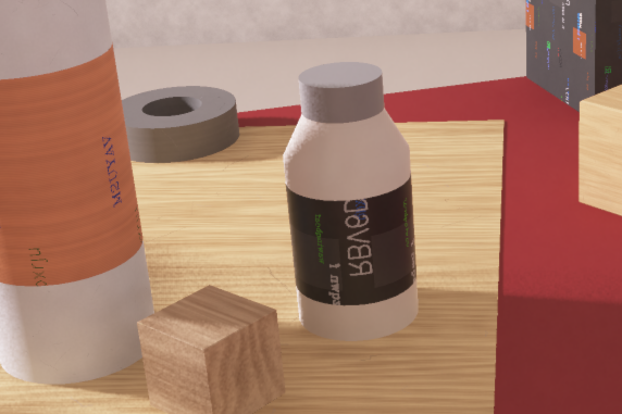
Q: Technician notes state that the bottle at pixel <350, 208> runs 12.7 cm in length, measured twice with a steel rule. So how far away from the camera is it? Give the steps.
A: Real span ≈ 12.7 cm (your figure)
Endpoints: (340, 62), (358, 340)
Apparent span = sqrt((358 - 340)^2 + (340 - 62)^2) = 279 px
Focal length ≈ 1280 px
Depth = focal length * real span / apparent span = 1280 * 12.7 / 279 = 58.3 cm
